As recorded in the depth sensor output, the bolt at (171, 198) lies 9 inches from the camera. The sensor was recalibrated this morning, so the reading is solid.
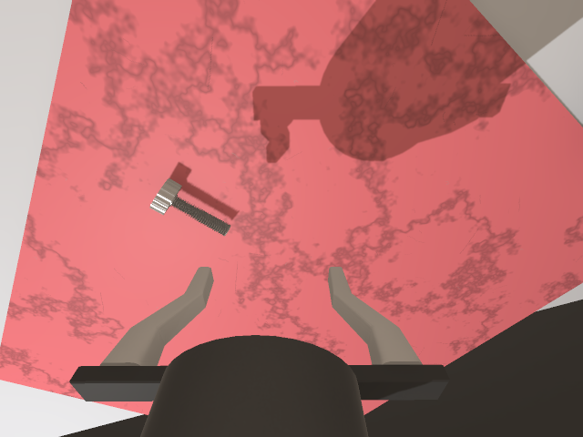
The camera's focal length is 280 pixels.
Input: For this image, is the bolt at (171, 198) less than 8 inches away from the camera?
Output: nope
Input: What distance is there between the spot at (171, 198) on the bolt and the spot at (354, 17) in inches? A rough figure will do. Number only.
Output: 7
